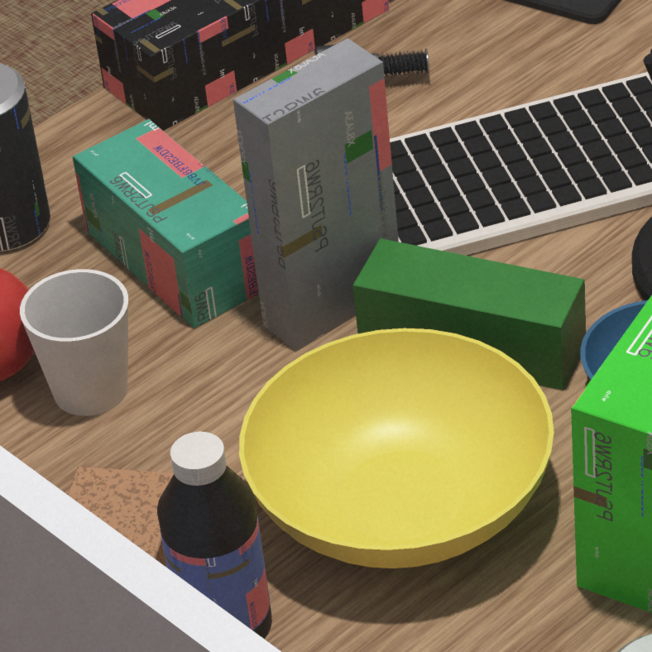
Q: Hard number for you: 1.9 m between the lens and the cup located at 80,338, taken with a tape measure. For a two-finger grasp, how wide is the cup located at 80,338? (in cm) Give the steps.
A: Depth = 190.0 cm (as stated)
Endpoints: (31, 342), (127, 342)
Span in the image = 127 − 31 = 96 px
Focal length ≈ 2730 px
True span = depth × span in the image / focal length = 190.0 × 96 / 2730 = 6.7 cm
